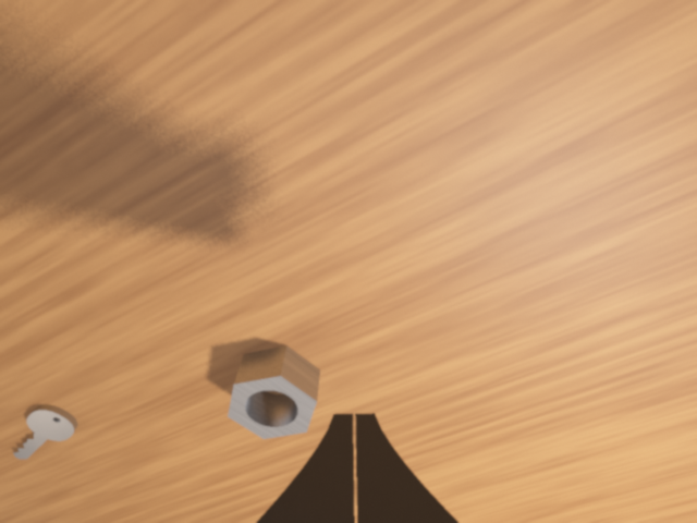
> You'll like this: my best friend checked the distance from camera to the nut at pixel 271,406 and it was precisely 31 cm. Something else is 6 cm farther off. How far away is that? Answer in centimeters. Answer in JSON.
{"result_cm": 37}
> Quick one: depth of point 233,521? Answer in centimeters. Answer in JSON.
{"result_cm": 40.3}
